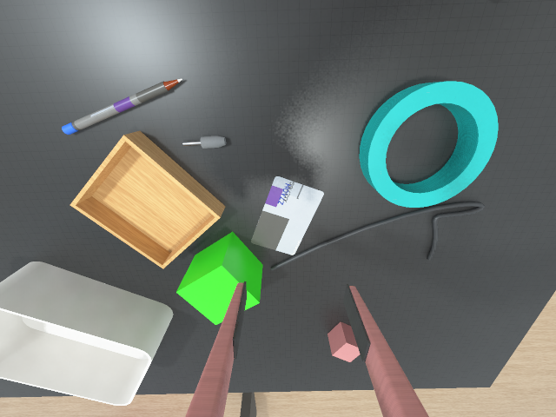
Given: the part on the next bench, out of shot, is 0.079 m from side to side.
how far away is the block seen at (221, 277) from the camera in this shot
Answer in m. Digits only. 0.21
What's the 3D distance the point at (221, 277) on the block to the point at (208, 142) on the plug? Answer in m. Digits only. 0.12
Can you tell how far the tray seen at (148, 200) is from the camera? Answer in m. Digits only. 0.24
